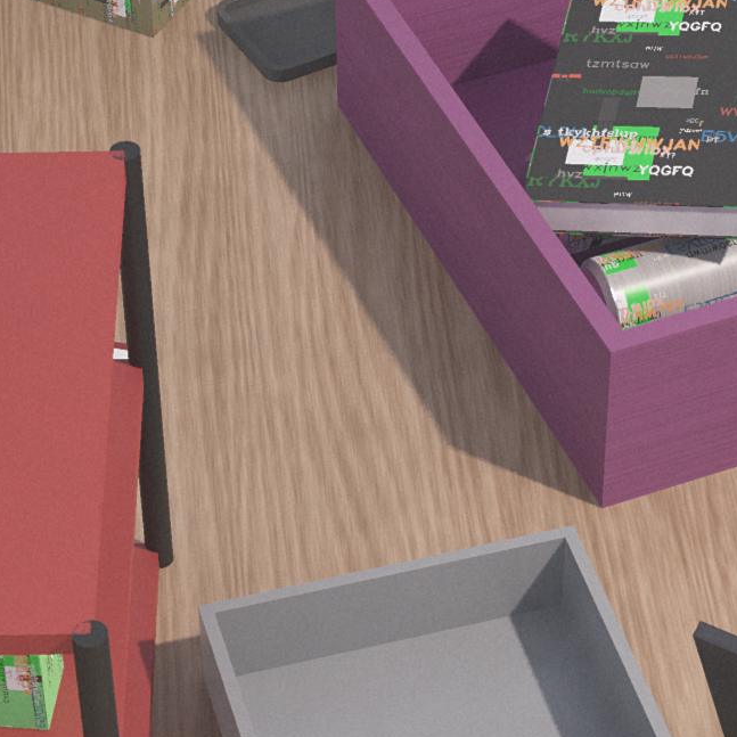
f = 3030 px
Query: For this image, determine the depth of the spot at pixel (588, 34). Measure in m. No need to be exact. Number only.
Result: 1.9
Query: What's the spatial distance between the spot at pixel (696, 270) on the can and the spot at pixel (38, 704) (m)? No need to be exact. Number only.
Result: 0.6
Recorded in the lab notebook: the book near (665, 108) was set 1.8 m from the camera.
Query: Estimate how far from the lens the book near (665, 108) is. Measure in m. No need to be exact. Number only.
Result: 1.8
